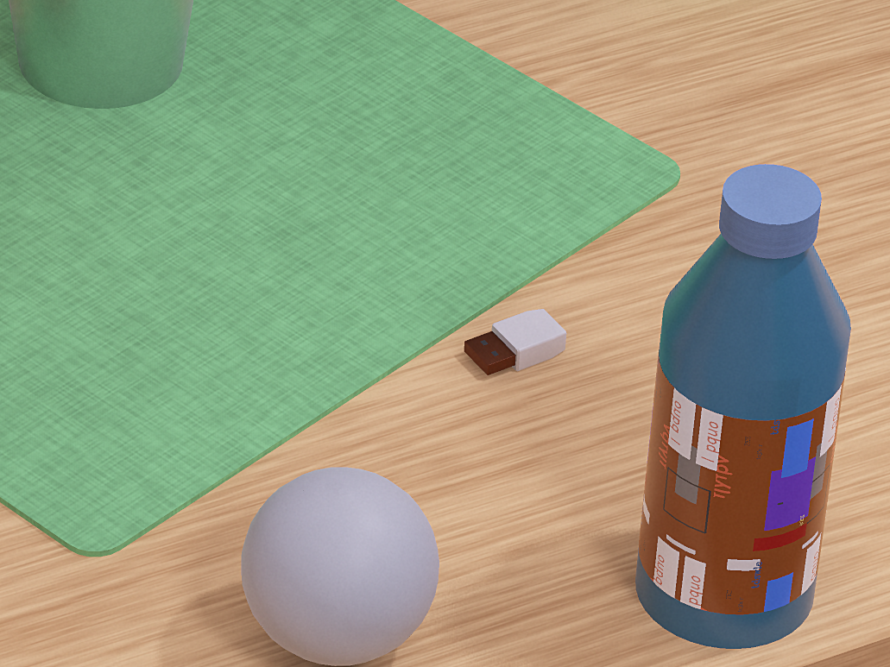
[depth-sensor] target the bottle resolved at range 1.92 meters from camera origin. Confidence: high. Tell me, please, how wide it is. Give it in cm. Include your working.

Distance ~ 192.0 cm (from the question)
Edges: (654, 394), (839, 418)
Size in the image = sqrt((839 - 654)**2 + (418 - 394)**2) = 187 px
Focal length ~ 4470 px
True size = distance * size in the image / focal length = 192.0 * 187 / 4470 = 8.0 cm
